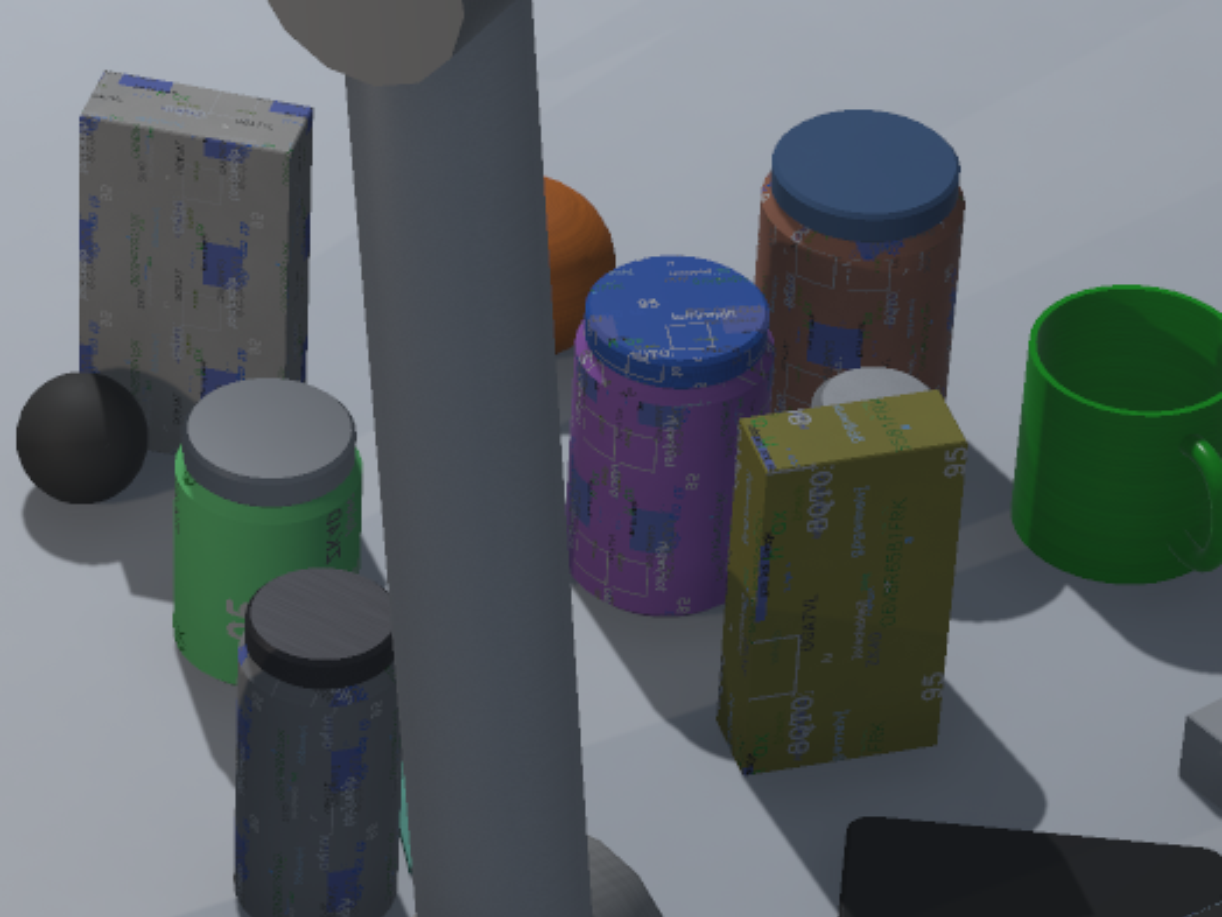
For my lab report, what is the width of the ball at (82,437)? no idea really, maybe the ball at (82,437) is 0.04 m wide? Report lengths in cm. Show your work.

Distance ≈ 296.7 cm
Edge pixels: (17, 437), (148, 437)
Size in pixels = 148 - 17 = 131 px
Focal length ≈ 6990 px
True size = distance × size in pixels / focal length = 296.7 × 131 / 6990 = 5.6 cm
